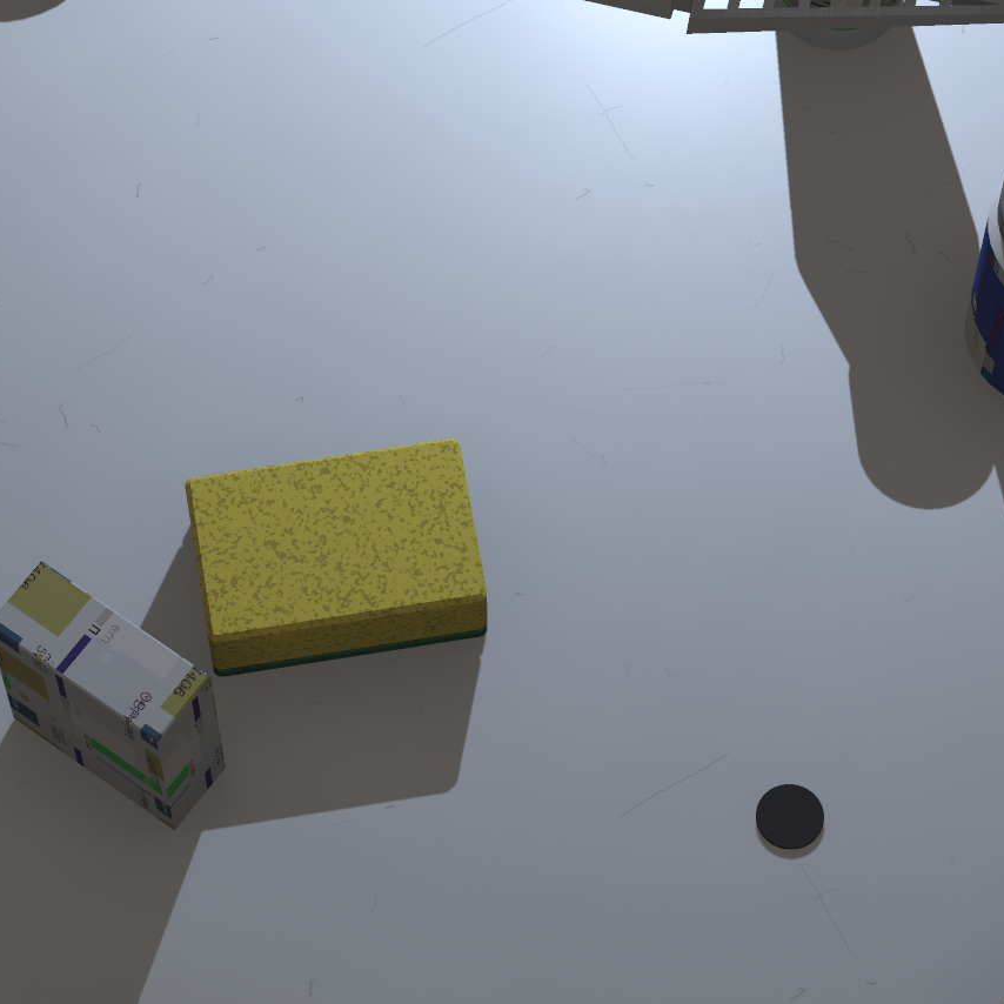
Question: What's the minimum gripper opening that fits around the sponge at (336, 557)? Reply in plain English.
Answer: The width across the sponge at (336, 557) works out to 0.1 metres.

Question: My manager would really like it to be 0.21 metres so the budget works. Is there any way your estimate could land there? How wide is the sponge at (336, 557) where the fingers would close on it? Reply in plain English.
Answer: The width of the sponge at (336, 557) is 0.1 metres.

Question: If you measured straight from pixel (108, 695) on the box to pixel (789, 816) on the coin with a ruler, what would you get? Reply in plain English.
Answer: A string stretched from pixel (108, 695) on the box to pixel (789, 816) on the coin would measure 0.25 metres.

